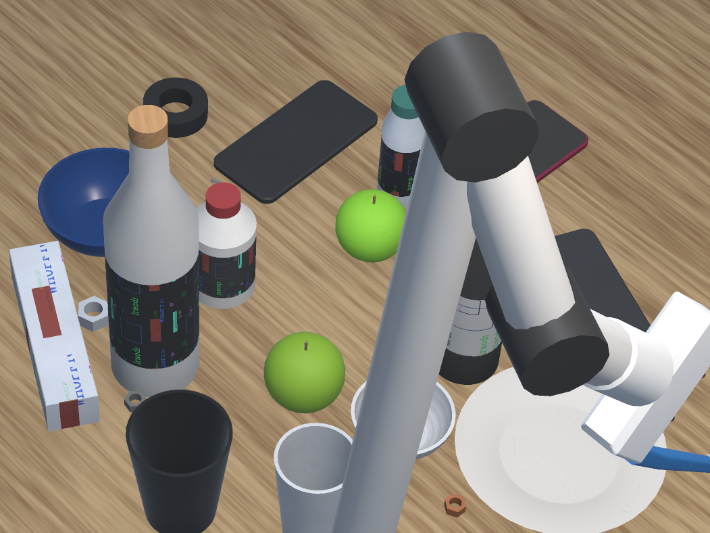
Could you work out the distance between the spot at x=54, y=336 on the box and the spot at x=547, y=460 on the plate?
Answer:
Approximately 0.43 metres.
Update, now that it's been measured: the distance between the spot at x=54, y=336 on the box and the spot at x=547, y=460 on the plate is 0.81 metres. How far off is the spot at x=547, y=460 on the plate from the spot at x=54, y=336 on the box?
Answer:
0.81 metres.
